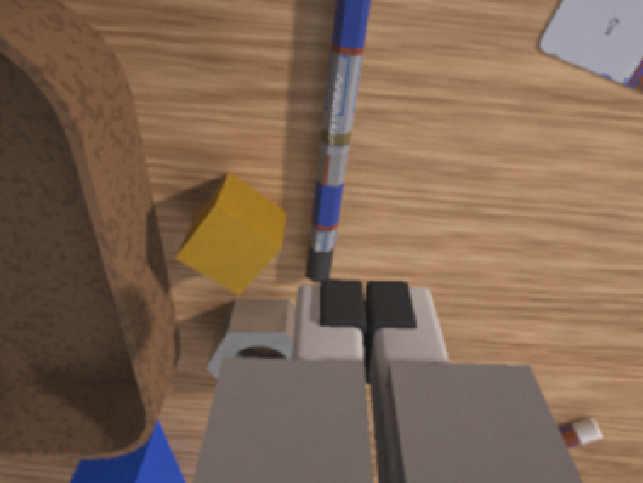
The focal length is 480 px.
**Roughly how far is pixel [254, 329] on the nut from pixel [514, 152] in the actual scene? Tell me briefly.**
Straight line: 11 cm.

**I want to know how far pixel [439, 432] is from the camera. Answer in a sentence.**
It's roughly 7 cm from the lens.

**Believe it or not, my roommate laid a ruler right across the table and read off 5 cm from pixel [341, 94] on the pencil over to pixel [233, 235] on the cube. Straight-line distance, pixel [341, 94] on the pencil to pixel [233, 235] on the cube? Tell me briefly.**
5 cm

